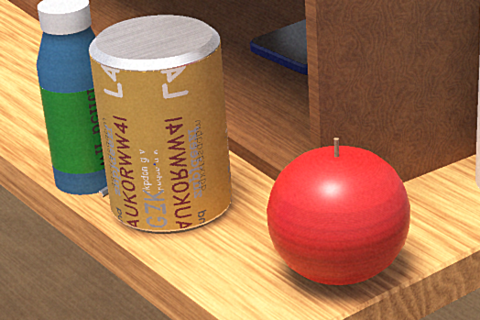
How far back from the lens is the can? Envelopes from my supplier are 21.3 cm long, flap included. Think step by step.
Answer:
Actual size ~ 12.7 cm
Endpoints: (150, 15), (179, 232)
Size in pixels = sqrt((179 - 150)**2 + (232 - 15)**2) = 219 px
Focal length ~ 1240 px
Distance from the camera = focal length * actual size / size in pixels = 1240 * 12.7 / 219 = 71.9 cm
